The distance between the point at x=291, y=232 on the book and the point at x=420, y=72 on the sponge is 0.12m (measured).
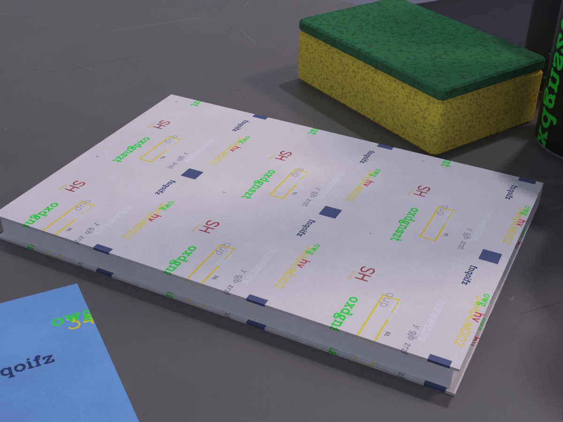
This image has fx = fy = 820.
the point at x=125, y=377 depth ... 0.263m
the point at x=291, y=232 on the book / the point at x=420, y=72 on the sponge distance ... 0.12m
